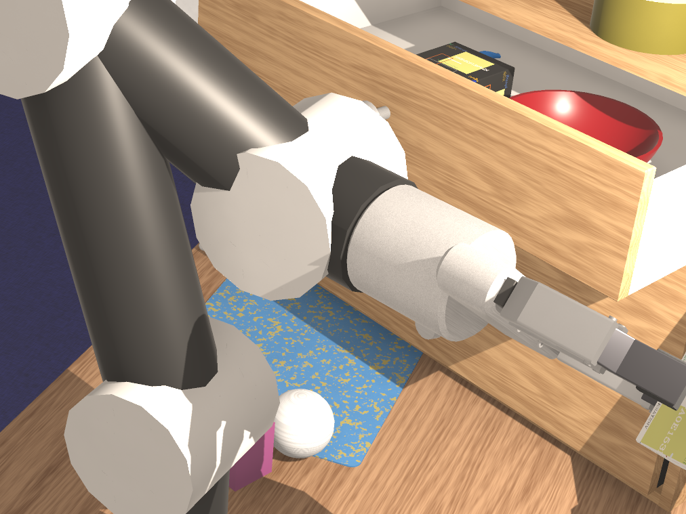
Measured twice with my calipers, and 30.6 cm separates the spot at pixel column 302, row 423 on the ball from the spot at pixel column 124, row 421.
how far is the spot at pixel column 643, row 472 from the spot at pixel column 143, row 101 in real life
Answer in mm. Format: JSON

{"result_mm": 607}

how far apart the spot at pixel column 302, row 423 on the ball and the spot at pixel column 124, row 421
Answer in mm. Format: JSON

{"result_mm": 306}

